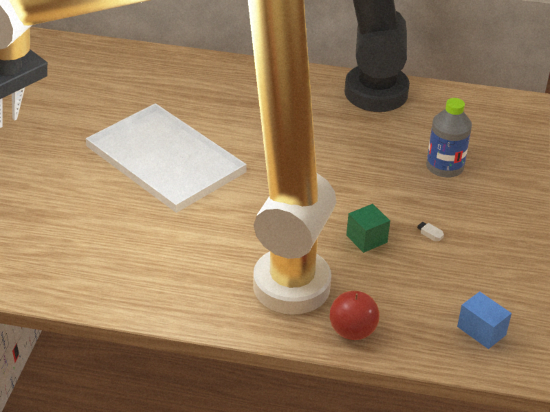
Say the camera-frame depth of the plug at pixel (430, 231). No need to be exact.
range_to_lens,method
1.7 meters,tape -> 1.7 meters
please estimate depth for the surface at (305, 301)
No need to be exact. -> approx. 1.5 meters
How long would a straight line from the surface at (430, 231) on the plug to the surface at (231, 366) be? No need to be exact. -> approx. 1.1 meters
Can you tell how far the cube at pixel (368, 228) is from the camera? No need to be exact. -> approx. 1.6 meters
